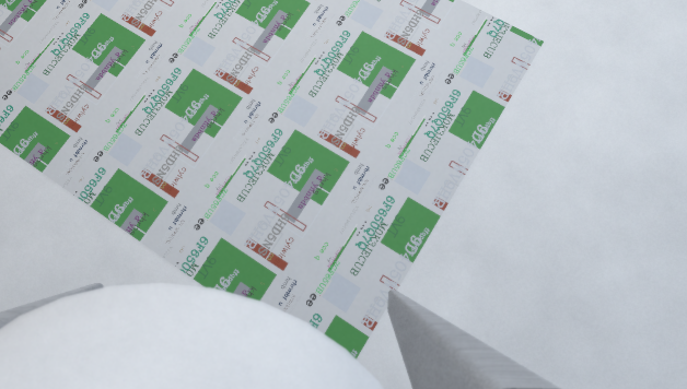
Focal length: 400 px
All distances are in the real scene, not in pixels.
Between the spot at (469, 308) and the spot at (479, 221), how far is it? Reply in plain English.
Roughly 4.3 cm in a straight line.
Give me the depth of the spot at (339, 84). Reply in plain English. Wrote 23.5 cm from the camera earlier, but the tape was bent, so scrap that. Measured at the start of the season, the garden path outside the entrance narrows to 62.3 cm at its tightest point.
Depth: 22 cm.
